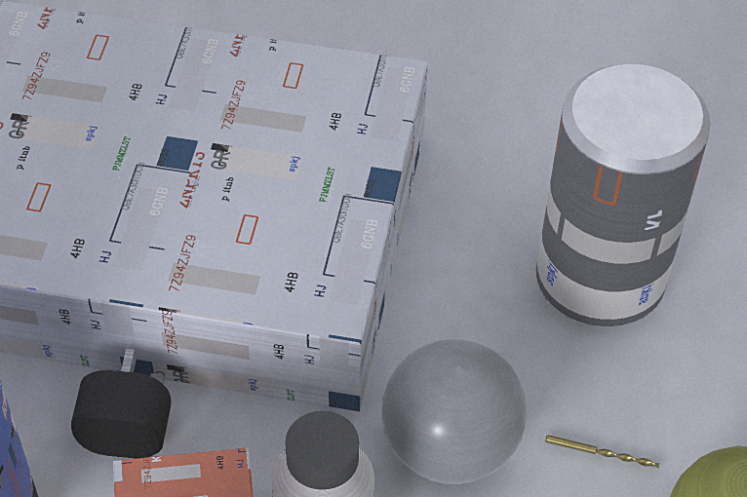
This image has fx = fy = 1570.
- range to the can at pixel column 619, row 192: 27.5in
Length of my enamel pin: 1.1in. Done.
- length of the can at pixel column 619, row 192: 5.1in
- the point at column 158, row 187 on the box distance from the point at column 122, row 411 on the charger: 4.7in
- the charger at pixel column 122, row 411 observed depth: 28.2in
